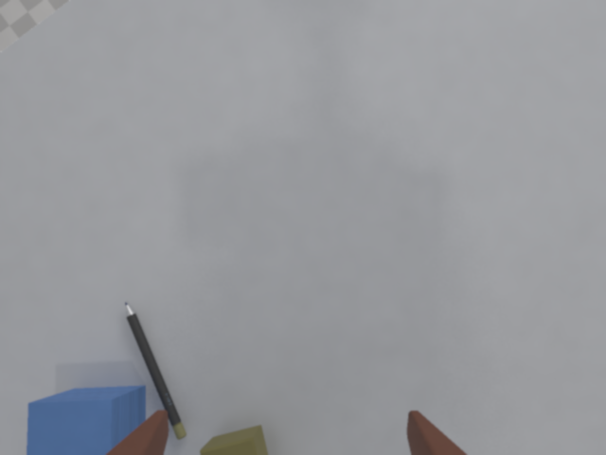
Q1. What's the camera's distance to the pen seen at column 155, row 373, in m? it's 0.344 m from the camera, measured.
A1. From what you told me, 0.344 m.

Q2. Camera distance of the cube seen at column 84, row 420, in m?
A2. That's 0.297 m.

